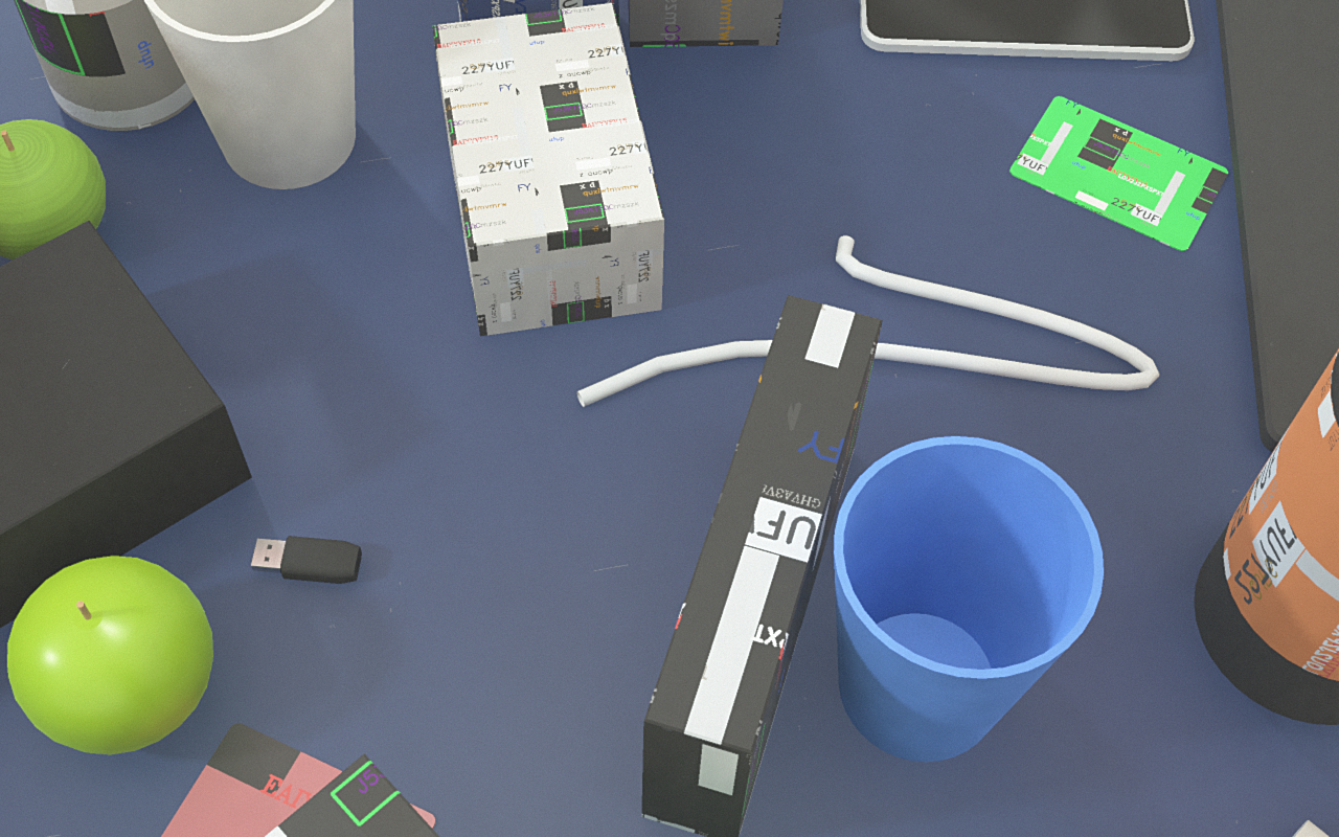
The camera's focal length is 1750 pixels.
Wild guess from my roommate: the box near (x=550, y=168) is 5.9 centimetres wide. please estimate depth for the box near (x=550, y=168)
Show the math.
Physical size ≈ 7.9 cm
Endpoints: (455, 182), (648, 151)
Size in pixels = sqrt((648 - 455)^2 + (182 - 151)^2) = 195 px
Depth = focal length * physical size / size in pixels = 1750 * 7.9 / 195 = 70.9 cm
